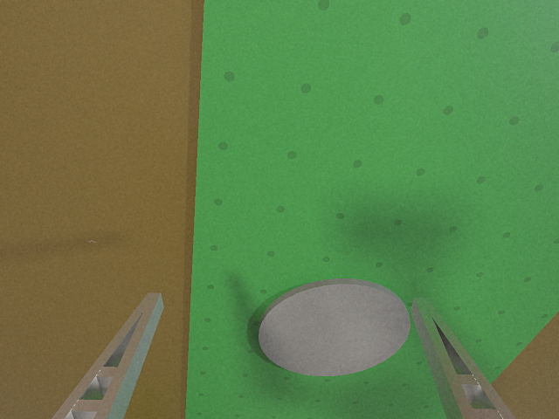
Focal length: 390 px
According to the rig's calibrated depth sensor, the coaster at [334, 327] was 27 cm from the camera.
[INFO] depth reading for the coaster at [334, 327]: 27 cm
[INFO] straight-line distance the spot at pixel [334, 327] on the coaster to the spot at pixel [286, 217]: 10.1 cm
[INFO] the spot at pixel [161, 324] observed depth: 27.4 cm
